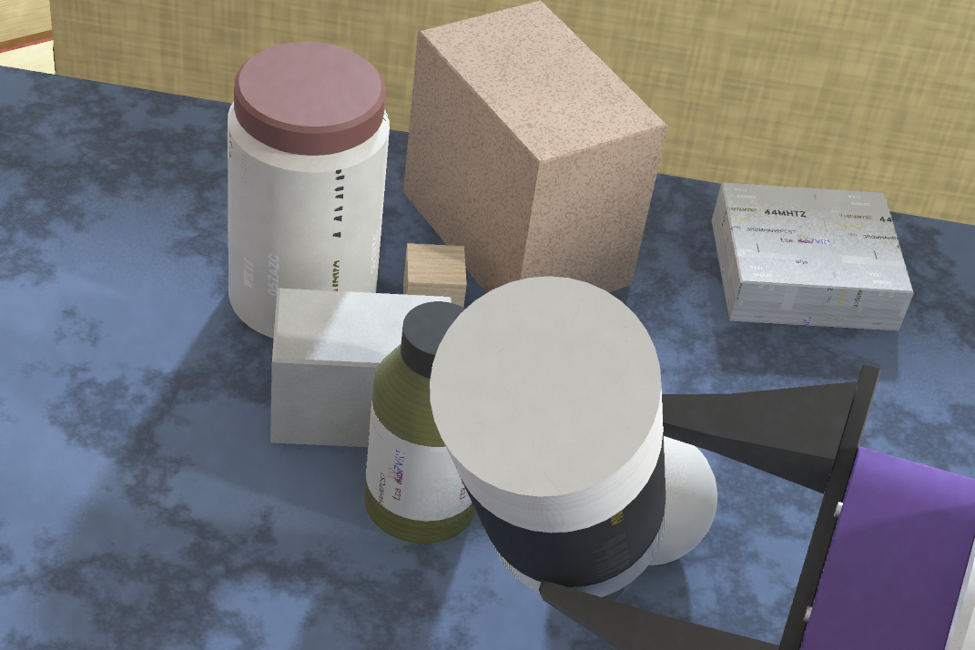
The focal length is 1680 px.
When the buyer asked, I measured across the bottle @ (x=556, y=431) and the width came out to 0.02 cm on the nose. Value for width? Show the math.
0.02 cm can't be right, so I'll go by the picture.
Depth ≈ 44.0 cm
Endpoints: (445, 444), (663, 434)
Apparent size = √((663 - 445)² + (444 - 434)²) = 218 px
Real size = depth × apparent size / focal length = 44.0 × 218 / 1680 = 5.7 cm
